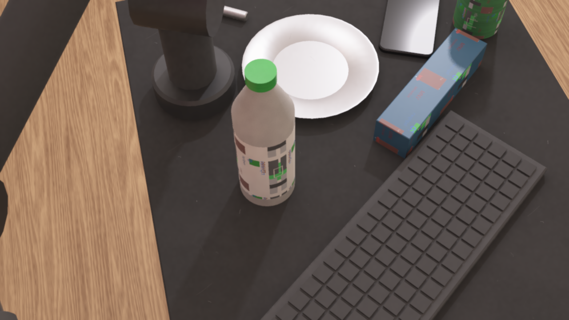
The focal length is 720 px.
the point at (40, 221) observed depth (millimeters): 1616
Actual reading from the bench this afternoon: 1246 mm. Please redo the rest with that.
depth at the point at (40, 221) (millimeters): 1246
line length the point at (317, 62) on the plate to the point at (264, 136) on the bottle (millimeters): 193
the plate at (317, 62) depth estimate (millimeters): 700
